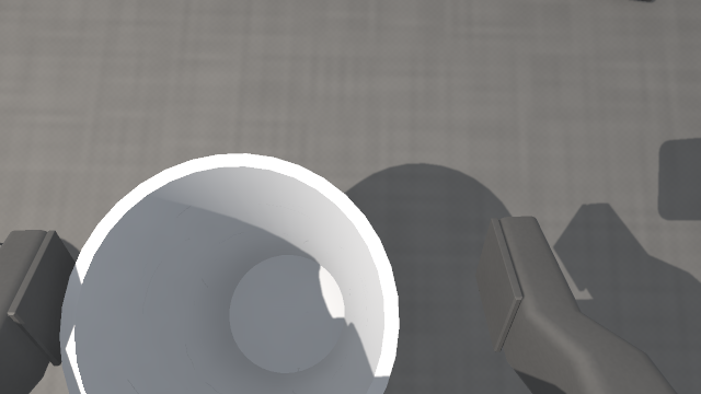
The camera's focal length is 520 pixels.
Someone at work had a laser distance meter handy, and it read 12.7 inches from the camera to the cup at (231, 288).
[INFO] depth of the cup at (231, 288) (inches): 12.7
